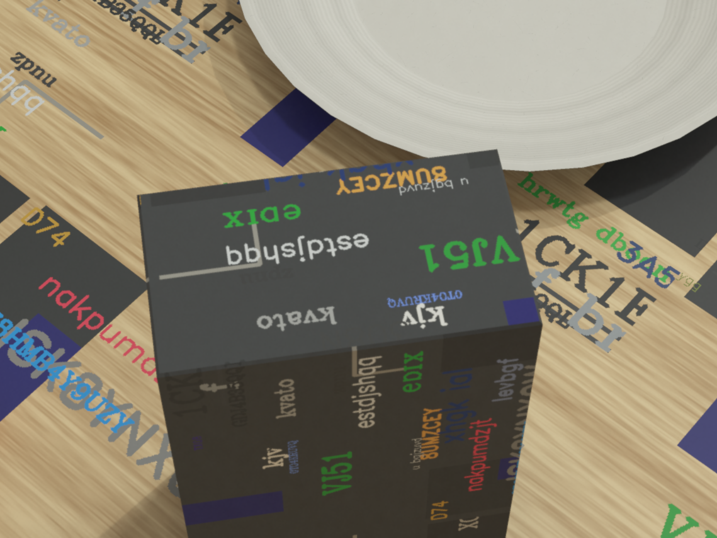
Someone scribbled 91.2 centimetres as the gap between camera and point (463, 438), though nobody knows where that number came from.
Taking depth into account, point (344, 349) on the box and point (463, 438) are 6.8 centimetres apart.
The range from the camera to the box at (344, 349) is 43.5 centimetres.
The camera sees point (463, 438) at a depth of 48.7 centimetres.
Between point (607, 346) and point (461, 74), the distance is 13.6 centimetres.
